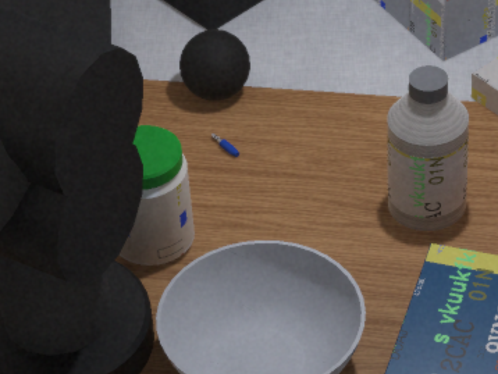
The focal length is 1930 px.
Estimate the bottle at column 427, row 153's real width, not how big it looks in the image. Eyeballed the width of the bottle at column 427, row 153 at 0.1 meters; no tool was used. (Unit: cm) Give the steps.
Depth ≈ 150.6 cm
Endpoints: (387, 148), (468, 148)
Apparent size = 468 - 387 = 81 px
True size = depth · apparent size / focal length = 150.6 · 81 / 1930 = 6.3 cm
